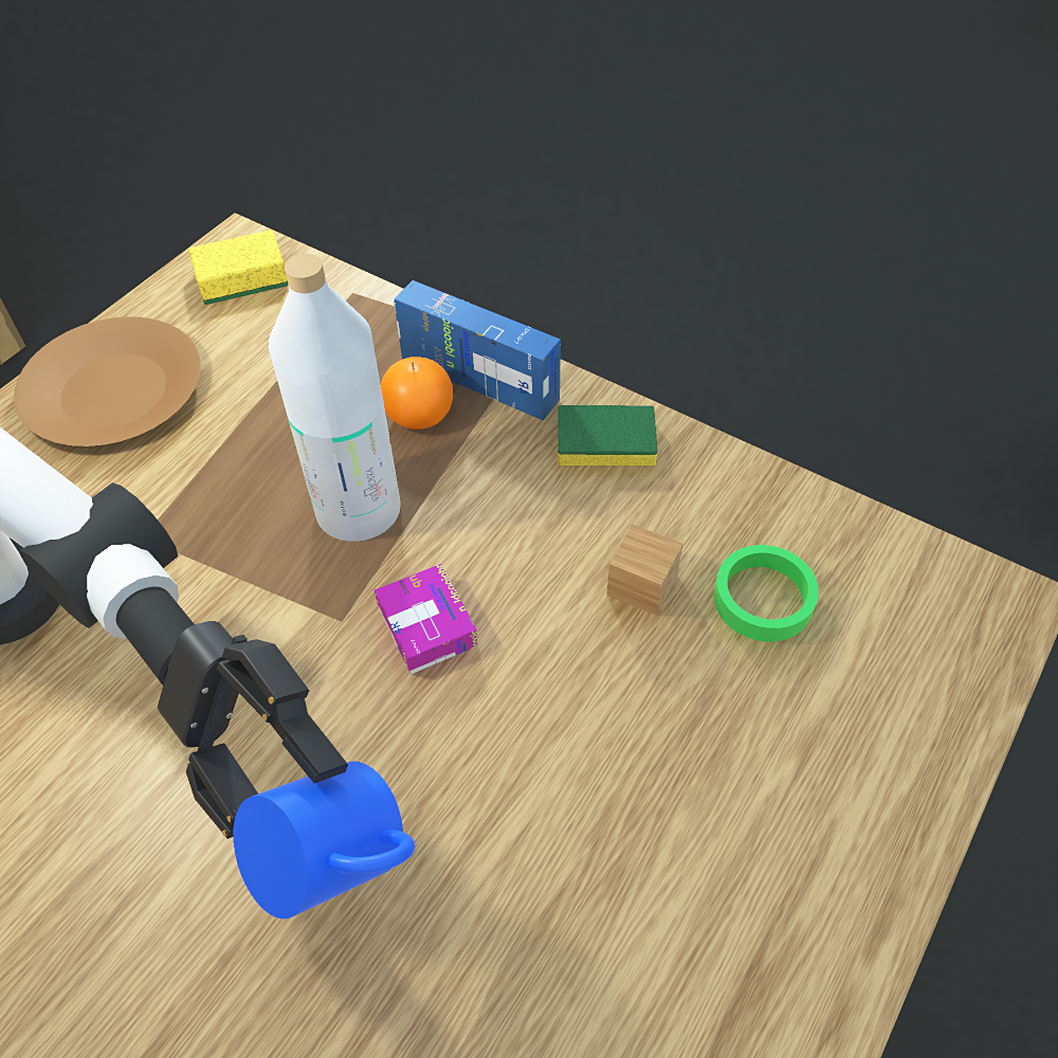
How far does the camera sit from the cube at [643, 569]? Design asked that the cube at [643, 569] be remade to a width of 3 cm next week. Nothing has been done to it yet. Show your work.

Physical size ≈ 5.9 cm
Edge pixels: (614, 557), (673, 581)
Size in pixels = √((673 - 614)² + (581 - 557)²) = 64 px
Focal length ≈ 1050 px
Distance = focal length × physical size / size in pixels = 1050 × 5.9 / 64 = 96.8 cm
